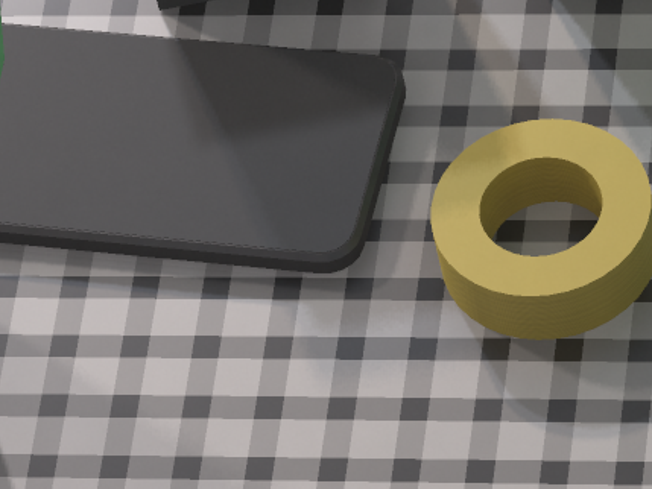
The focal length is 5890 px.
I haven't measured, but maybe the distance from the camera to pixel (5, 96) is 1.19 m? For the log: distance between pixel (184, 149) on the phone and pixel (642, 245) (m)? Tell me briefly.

0.13 m

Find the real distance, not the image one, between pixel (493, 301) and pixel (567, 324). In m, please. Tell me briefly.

They're about 0.02 m apart.

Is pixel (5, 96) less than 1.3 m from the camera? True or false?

False

